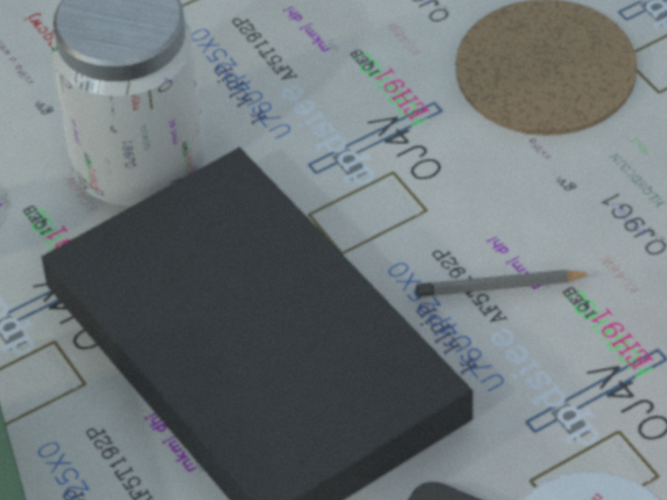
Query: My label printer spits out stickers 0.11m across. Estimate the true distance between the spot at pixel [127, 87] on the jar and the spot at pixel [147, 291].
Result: 0.1m
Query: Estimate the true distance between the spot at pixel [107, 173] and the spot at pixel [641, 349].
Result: 0.28m
